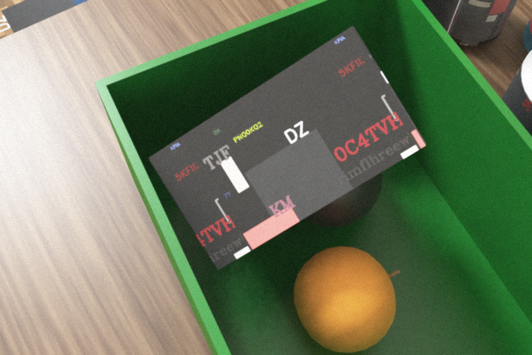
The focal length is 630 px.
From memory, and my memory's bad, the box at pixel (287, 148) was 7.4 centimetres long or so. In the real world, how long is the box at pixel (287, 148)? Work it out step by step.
Distance ≈ 32.7 cm
Edges: (182, 213), (389, 85)
Apparent span = √((389 − 182)² + (213 − 85)²) = 243 px
Actual span = distance × apparent span / focal length = 32.7 × 243 / 630 = 12.6 cm
